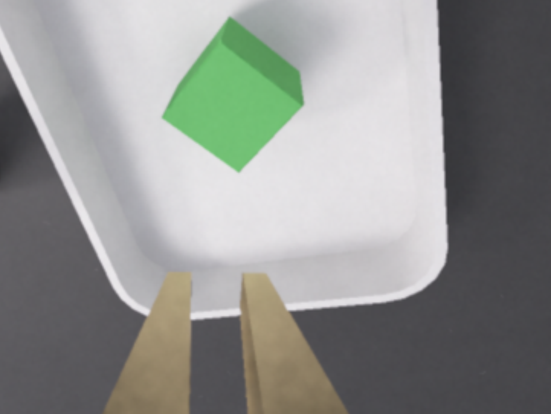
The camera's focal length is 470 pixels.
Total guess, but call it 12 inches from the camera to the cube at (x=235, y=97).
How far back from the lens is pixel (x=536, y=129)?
11.5 inches
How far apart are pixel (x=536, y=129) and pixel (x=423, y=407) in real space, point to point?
10.1 inches
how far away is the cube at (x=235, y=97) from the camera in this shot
8.7 inches
